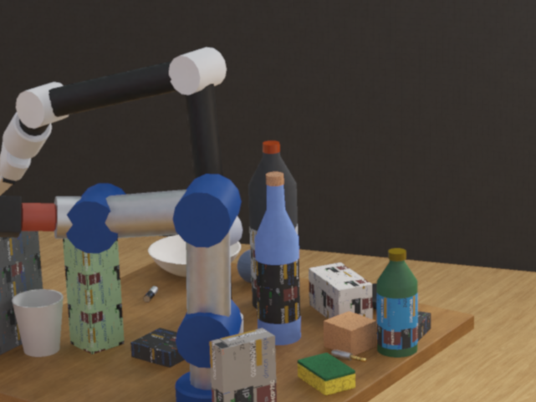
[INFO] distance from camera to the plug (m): 2.74
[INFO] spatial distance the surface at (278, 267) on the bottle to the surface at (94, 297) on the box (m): 0.32
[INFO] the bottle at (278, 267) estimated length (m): 0.31
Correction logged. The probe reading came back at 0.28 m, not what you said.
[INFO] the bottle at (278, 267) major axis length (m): 0.28
